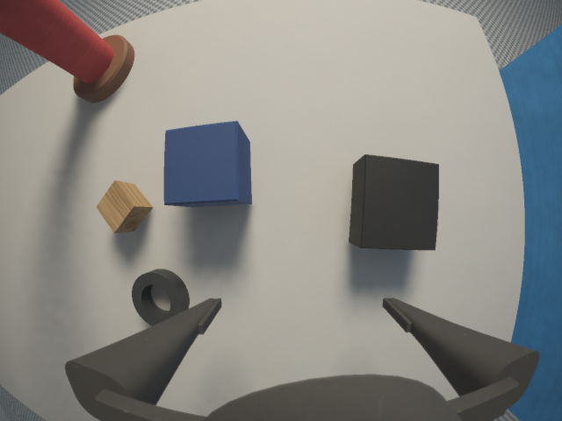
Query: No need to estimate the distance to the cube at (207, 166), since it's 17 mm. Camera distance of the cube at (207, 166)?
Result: About 16.6 centimetres, going by the photo. Is 17 mm a typo?
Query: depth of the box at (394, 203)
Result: The camera is 17.3 centimetres from the box at (394, 203).
